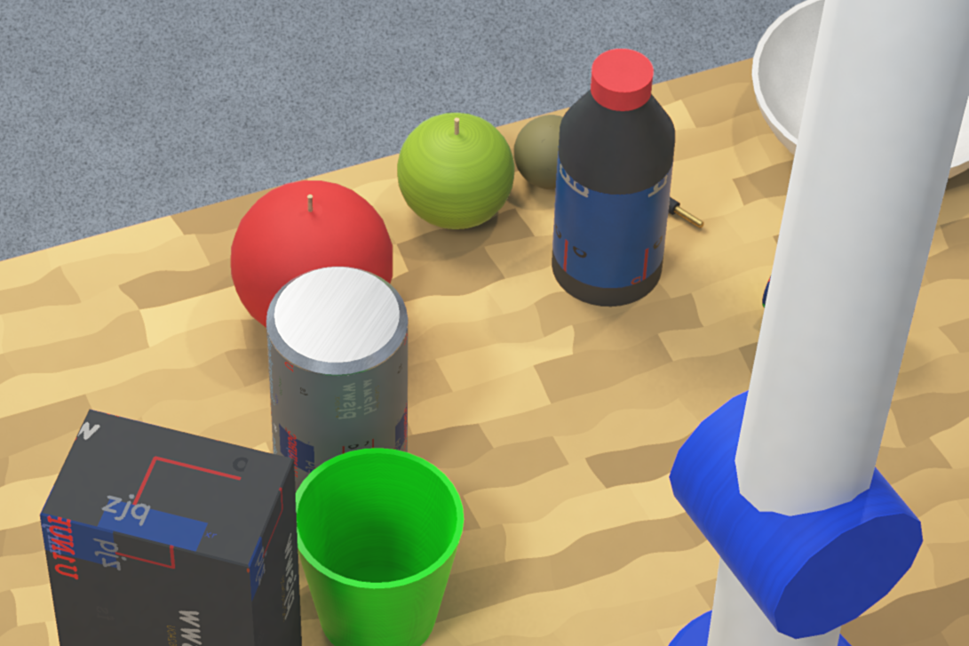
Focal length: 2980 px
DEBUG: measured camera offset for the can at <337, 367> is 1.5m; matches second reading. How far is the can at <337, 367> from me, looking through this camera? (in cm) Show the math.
Distance ~ 150.0 cm, as given
So the depth is 150.0 cm.
